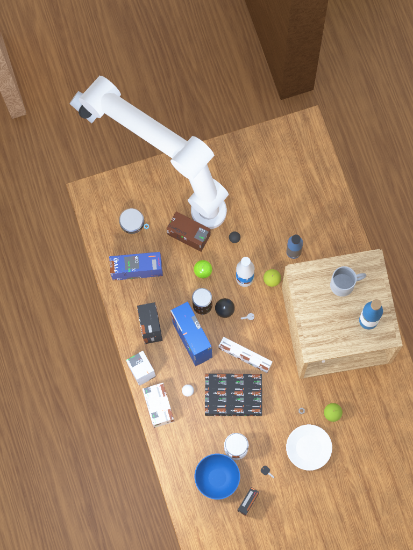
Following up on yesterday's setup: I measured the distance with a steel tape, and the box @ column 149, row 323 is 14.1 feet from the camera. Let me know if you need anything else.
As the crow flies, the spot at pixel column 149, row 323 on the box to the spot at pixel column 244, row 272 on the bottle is 1.1 feet.
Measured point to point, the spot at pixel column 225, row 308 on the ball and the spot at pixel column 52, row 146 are 4.6 feet apart.
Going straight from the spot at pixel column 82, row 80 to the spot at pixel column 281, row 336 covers 5.4 feet.
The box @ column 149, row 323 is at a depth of 14.1 feet.
